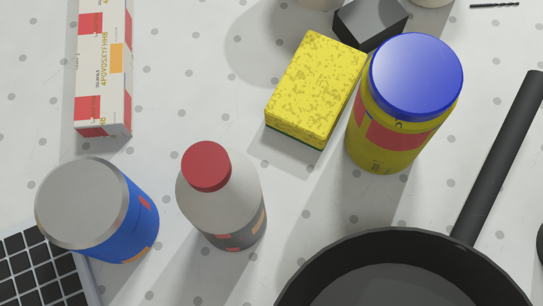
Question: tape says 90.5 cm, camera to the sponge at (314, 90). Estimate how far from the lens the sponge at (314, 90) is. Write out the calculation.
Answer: Distance = 90.5 cm (as stated)
No estimate is needed, so the answer is 90.5 cm.
